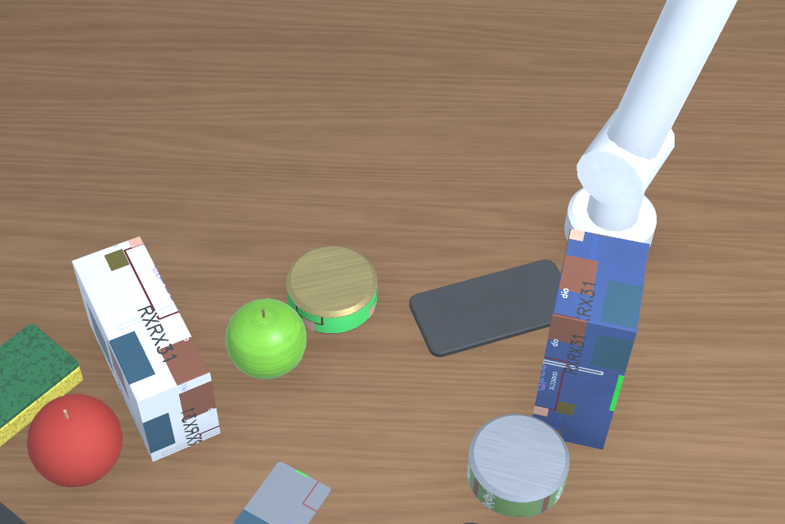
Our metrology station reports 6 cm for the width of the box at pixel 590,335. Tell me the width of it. 6 cm
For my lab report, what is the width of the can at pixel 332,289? 8 cm
